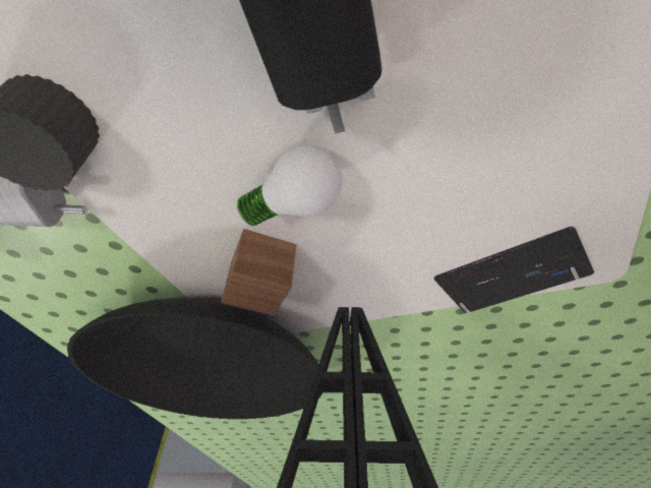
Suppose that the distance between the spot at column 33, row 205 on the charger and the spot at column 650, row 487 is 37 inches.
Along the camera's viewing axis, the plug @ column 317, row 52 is 4 inches out.
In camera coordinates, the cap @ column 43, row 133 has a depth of 6 inches.
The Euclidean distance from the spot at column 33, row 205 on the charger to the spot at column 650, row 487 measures 37 inches.
